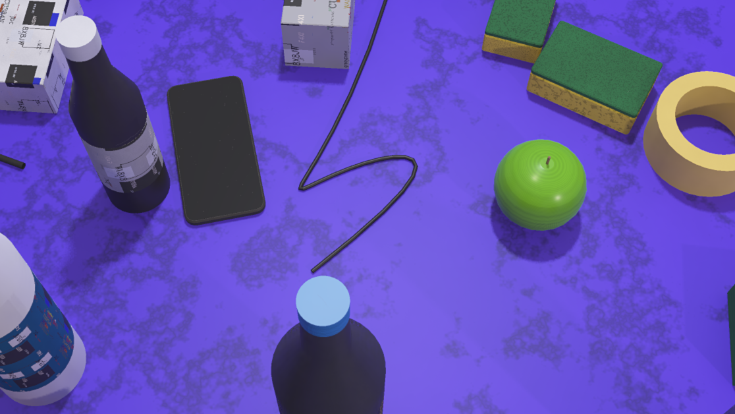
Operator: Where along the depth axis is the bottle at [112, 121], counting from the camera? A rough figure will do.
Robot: 77 cm
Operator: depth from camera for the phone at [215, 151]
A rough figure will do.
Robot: 92 cm
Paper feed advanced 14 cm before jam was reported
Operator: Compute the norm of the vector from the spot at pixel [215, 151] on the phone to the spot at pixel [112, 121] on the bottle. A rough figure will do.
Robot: 16 cm
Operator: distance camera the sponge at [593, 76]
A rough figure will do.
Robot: 93 cm
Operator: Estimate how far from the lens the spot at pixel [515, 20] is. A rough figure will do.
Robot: 97 cm
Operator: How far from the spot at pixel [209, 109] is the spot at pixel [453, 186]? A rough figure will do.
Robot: 25 cm
